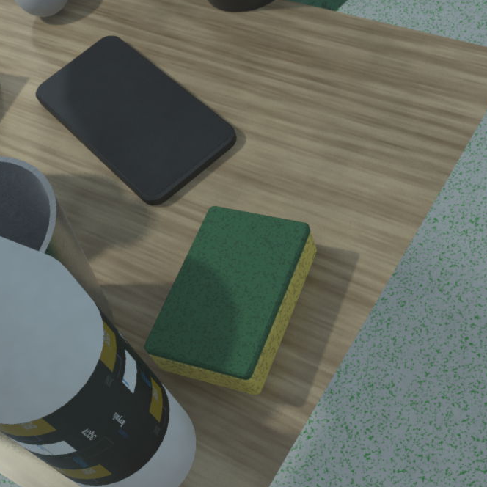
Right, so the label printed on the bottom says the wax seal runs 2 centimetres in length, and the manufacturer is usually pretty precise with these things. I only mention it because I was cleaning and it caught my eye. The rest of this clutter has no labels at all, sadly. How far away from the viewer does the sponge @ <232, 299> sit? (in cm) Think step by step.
Actual size: about 9.3 cm
Opposite edges: (198, 379), (263, 215)
Size in pixels = sqrt((263 - 198)^2 + (379 - 215)^2) = 176 px
Focal length: about 800 px
Distance from the camera = focal length * actual size / size in pixels = 800 * 9.3 / 176 = 42.3 cm
